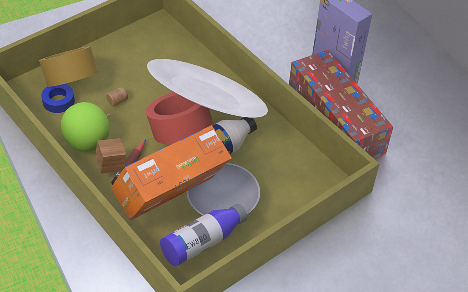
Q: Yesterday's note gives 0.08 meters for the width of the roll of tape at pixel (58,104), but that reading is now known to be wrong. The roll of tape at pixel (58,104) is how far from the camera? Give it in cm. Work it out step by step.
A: Real size ≈ 5.6 cm
Edges: (42, 101), (73, 96)
Size in the image = √((73 − 42)² + (101 − 96)²) = 31 px
Focal length ≈ 840 px
Depth = focal length × real size ÷ size in the image = 840 × 5.6 ÷ 31 = 151.7 cm
